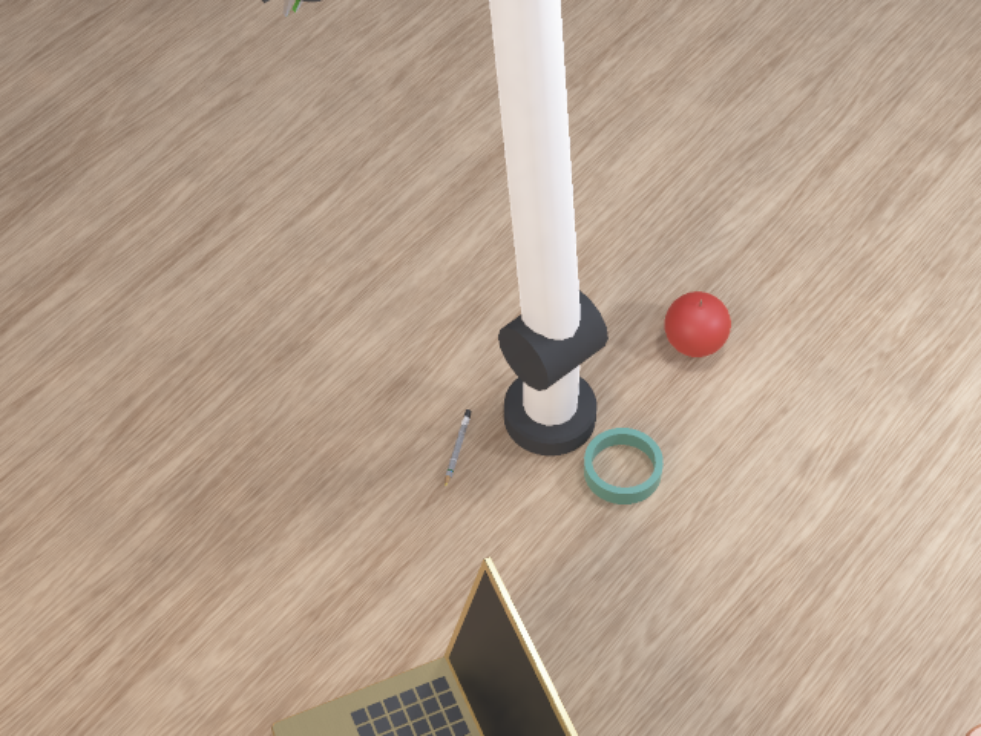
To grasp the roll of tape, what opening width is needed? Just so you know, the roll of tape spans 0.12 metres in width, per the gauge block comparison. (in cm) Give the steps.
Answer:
Actual size ≈ 12.0 cm (given)
So the width is 12.0 cm.
